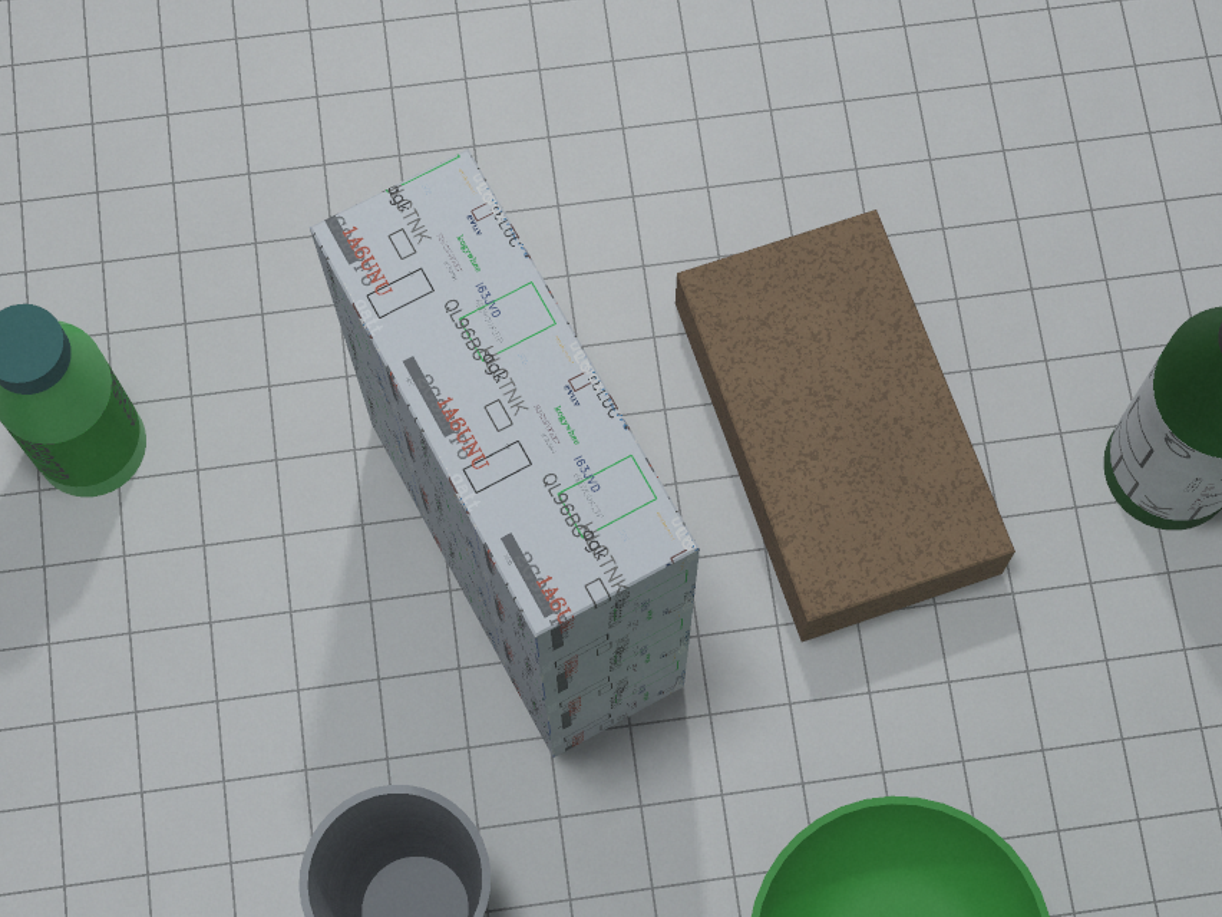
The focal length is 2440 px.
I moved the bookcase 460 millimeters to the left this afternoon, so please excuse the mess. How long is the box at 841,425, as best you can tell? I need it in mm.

154 millimeters

